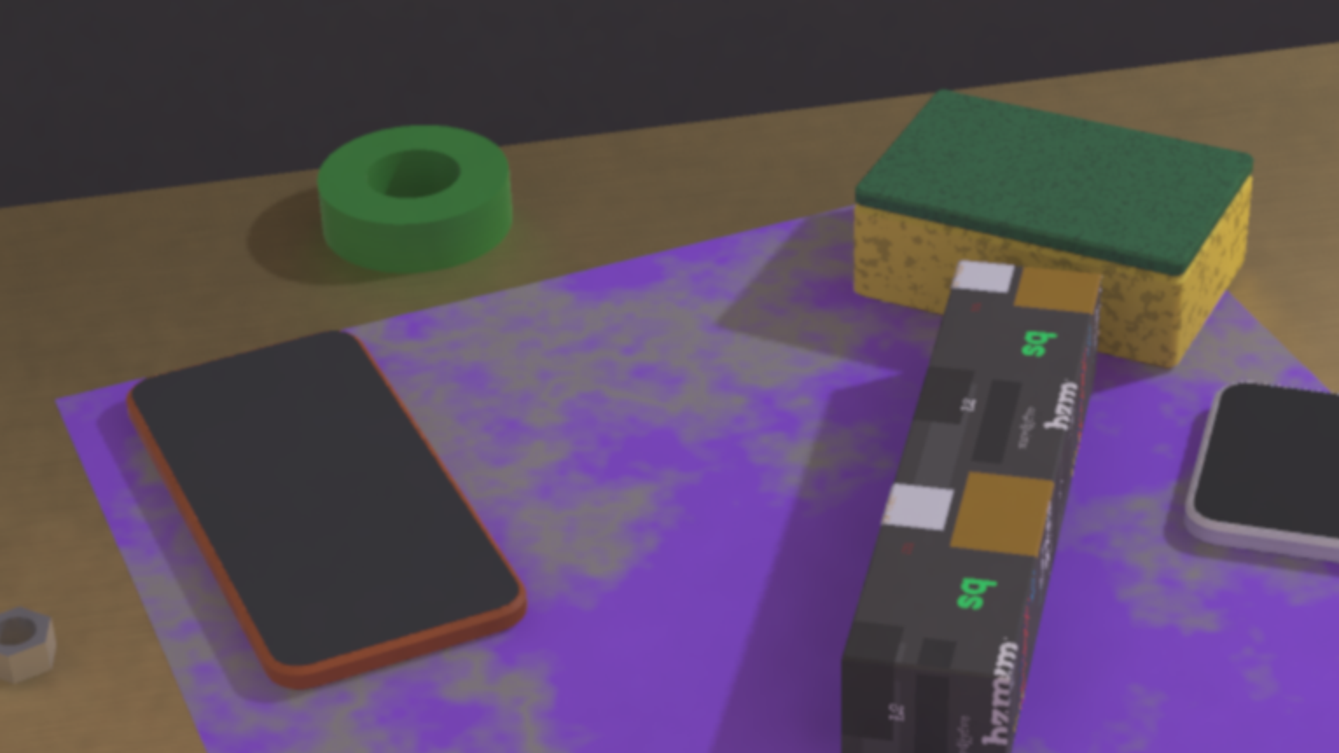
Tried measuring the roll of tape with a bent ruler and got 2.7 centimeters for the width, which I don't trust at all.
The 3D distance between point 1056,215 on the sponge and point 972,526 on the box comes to 15.8 centimeters.
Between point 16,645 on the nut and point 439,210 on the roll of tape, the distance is 23.6 centimeters.
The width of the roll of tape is 6.2 centimeters.
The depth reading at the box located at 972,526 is 83.7 centimeters.
